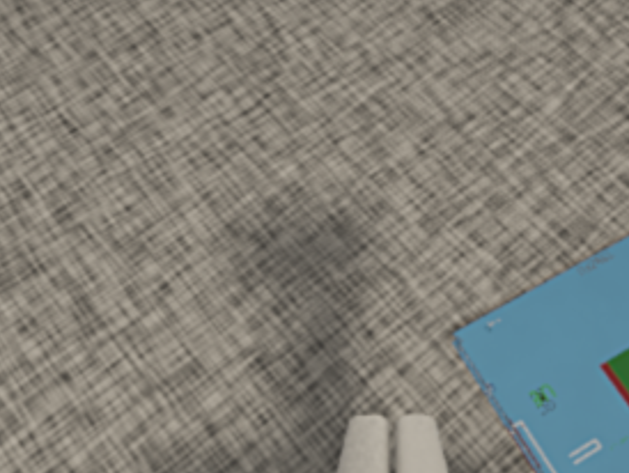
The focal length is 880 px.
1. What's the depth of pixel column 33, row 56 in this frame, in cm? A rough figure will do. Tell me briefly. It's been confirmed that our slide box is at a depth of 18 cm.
Roughly 51 cm from the viewpoint.
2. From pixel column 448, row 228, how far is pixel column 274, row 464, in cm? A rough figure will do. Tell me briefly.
About 14 cm apart.
